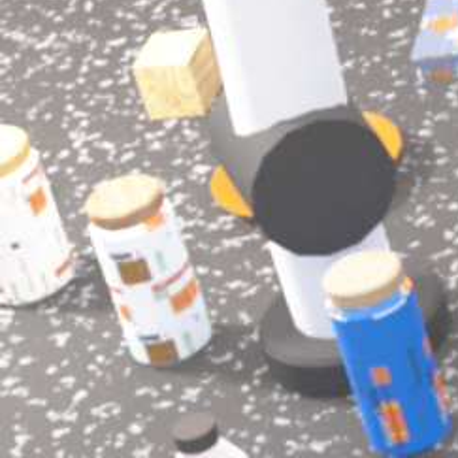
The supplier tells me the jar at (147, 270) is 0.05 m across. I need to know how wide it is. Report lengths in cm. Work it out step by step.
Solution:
Actual size ≈ 5.0 cm, as given
Answer: 5.0 cm
